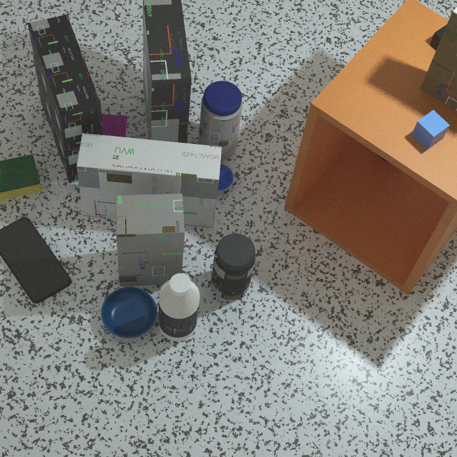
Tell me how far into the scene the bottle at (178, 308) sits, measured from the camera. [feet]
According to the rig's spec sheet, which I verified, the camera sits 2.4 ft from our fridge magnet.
Roughly 4.4 ft from the viewpoint.
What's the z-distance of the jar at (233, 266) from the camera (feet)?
4.5 ft from the camera.
